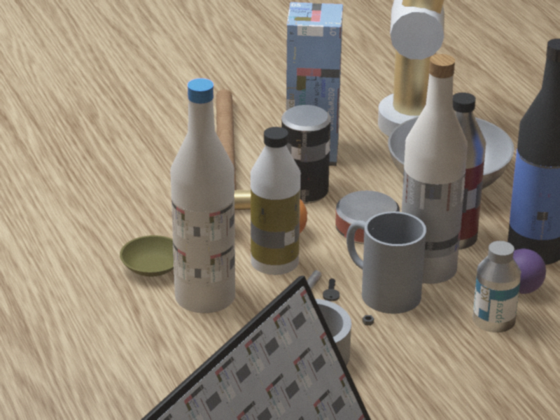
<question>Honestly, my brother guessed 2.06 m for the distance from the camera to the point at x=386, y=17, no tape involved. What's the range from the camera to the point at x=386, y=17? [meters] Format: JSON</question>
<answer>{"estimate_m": 2.66}</answer>
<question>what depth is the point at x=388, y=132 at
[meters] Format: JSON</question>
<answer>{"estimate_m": 2.33}</answer>
